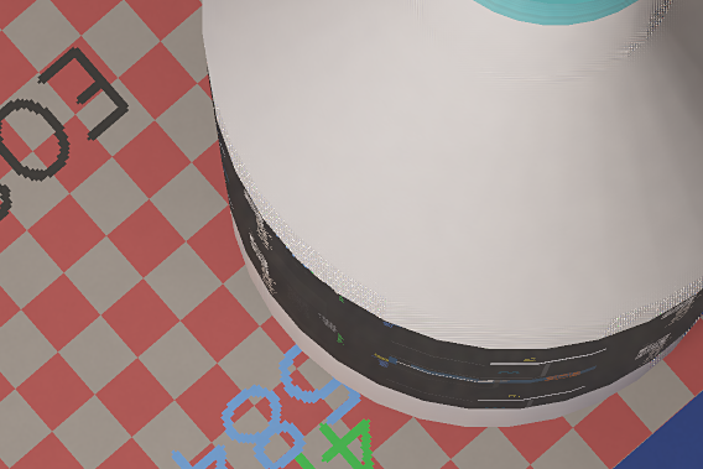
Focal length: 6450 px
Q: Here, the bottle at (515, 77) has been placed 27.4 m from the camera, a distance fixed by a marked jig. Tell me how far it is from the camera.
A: I think there's been a mix-up: it looks like 27.4 in, not 27.4 m.
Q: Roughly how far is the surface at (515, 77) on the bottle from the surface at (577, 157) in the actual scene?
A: 0.9 in.
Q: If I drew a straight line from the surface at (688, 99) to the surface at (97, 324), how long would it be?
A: 9.2 in.
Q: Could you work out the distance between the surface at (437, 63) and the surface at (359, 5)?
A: 0.5 in.
